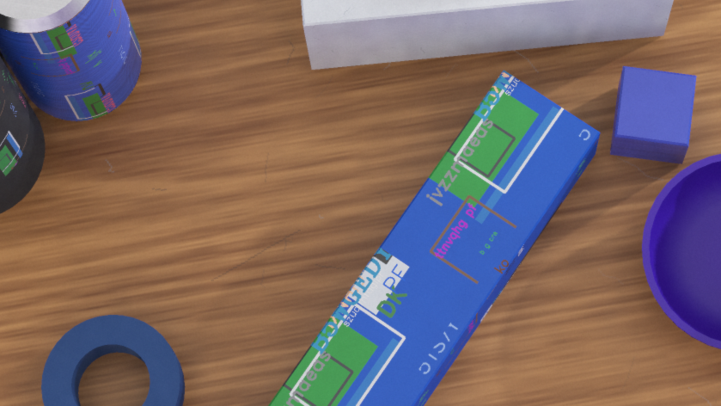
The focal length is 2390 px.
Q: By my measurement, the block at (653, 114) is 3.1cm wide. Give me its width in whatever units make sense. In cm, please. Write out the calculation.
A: Physical size = 3.1 cm, as given
So the width is 3.1 cm.
